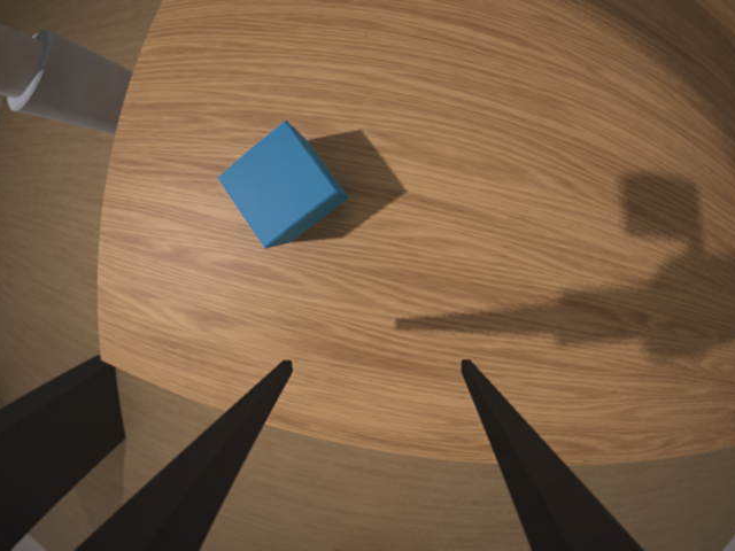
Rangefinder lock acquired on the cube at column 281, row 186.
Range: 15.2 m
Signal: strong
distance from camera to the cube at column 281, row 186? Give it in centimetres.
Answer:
It looks closer to 15.2 centimeters, so I'd double-check that 15.2 m.
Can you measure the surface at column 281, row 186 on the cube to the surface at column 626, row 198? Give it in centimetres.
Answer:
Approximately 22.1 centimeters.
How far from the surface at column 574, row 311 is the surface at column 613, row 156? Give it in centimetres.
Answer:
Approximately 11.2 centimeters.
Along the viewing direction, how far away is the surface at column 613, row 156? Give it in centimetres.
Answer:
Approximately 17.8 centimeters.
